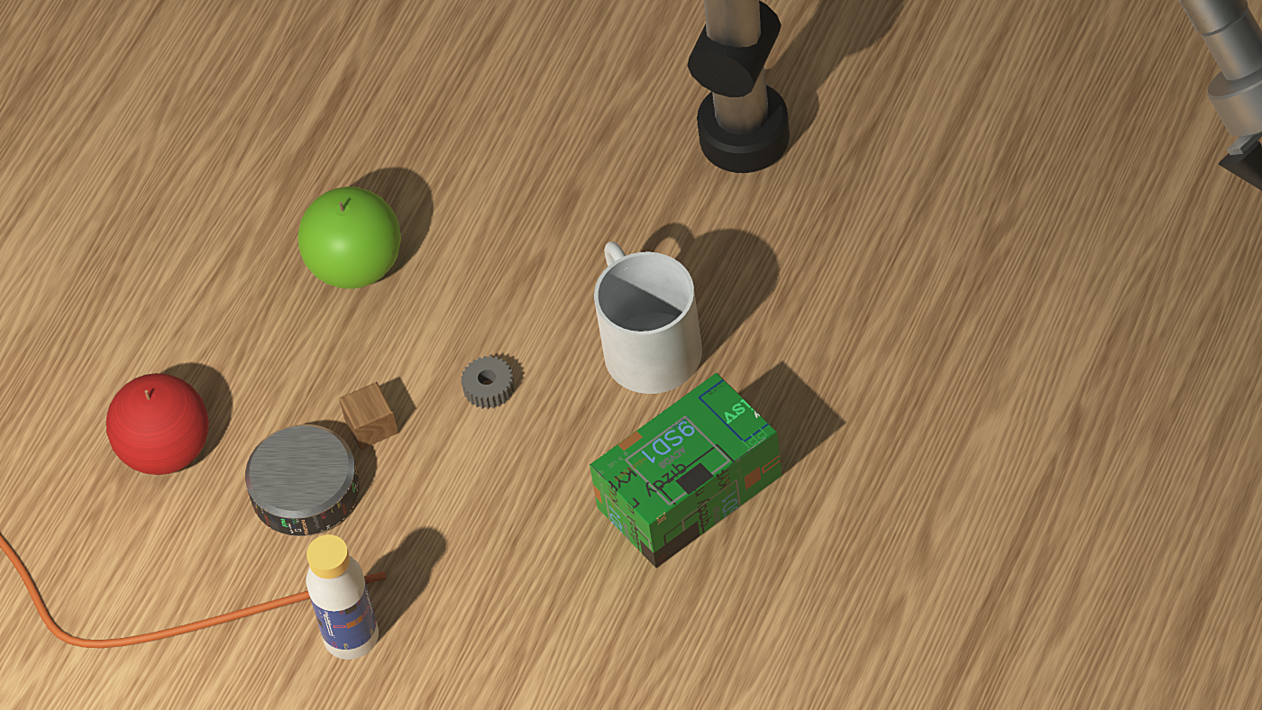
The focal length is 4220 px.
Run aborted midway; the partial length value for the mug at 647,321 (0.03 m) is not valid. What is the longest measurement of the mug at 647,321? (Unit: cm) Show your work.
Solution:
Depth ≈ 327.3 cm
Endpoints: (638, 252), (658, 392)
Size in pixels = √((658 − 638)² + (392 − 252)²) = 141 px
Physical size = depth × size in pixels / focal length = 327.3 × 141 / 4220 = 10.9 cm
